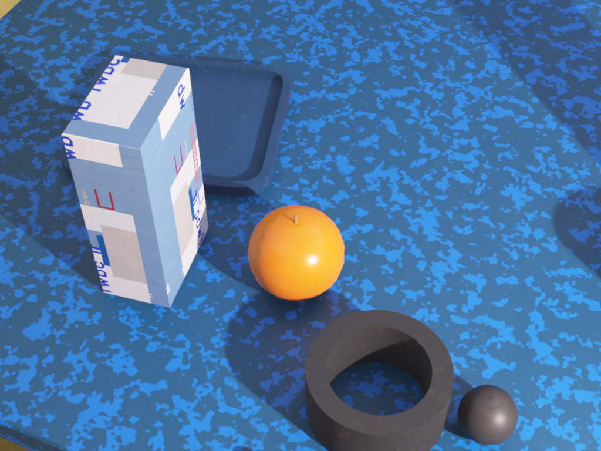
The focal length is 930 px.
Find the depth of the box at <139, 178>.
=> 65.9 cm
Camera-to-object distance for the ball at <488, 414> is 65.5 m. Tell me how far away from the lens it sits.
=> That 65.5 m doesn't fit this picture. I'd estimate 65.5 cm.
